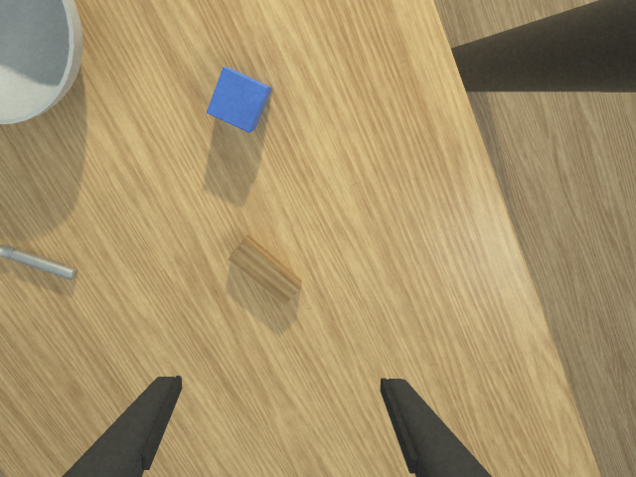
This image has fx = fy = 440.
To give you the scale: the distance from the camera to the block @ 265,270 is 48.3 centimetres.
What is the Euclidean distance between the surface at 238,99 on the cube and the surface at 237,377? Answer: 34.4 centimetres
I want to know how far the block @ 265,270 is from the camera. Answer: 48.3 centimetres
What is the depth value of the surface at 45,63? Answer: 43 centimetres
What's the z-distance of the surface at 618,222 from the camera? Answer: 146.1 centimetres
